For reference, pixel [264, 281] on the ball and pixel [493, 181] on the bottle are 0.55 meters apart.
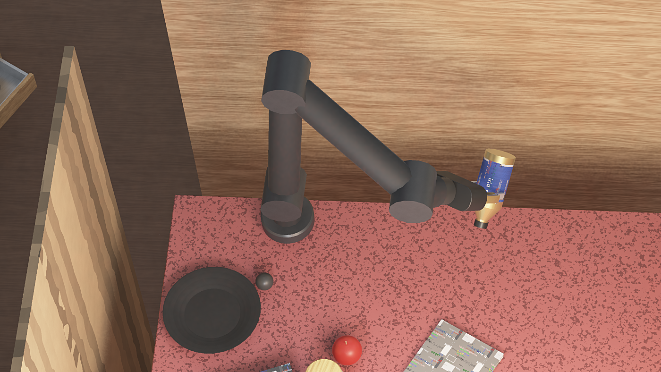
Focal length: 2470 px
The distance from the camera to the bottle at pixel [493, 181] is 5.23 meters.
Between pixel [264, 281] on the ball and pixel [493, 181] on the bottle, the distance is 0.55 meters.
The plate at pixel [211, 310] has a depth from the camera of 5.37 meters.
